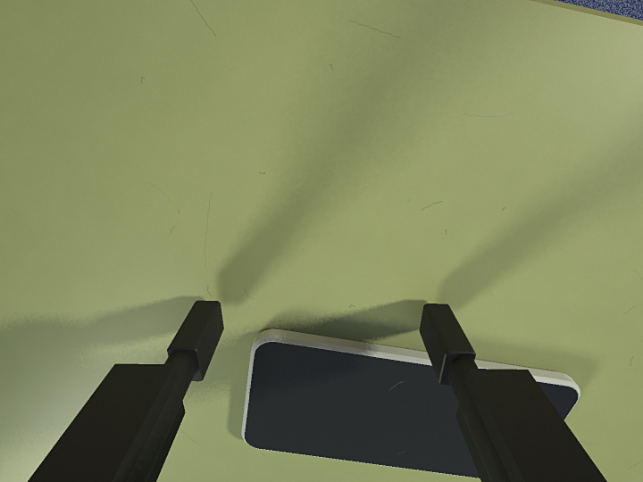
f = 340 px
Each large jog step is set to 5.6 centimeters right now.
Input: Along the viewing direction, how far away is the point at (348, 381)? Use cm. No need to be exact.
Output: 16 centimeters
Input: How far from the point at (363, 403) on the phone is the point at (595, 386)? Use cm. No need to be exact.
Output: 12 centimeters
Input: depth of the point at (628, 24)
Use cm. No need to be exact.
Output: 11 centimeters
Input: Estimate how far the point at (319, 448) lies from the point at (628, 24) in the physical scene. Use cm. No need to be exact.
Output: 22 centimeters
